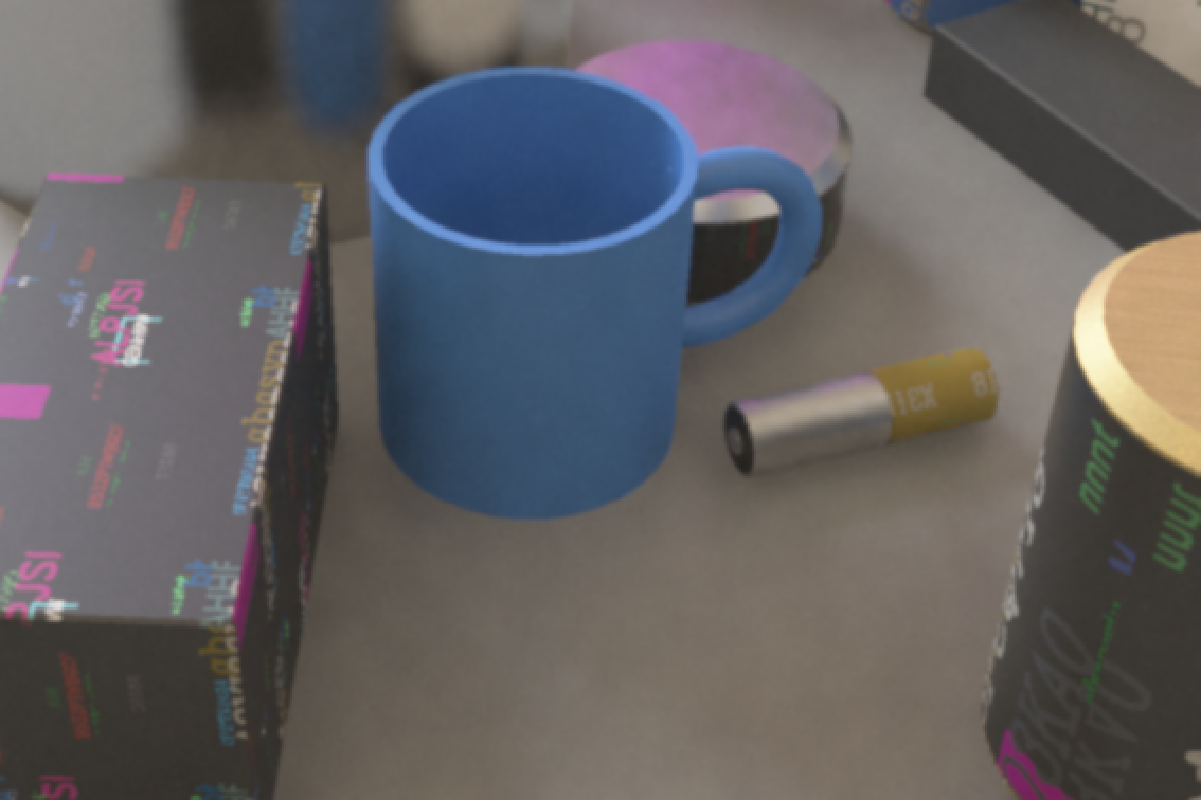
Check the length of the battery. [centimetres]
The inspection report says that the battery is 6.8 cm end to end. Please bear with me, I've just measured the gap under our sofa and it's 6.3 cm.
It's 6.8 cm, as stated.
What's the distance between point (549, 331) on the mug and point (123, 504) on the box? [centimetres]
Straight line: 10.5 cm.
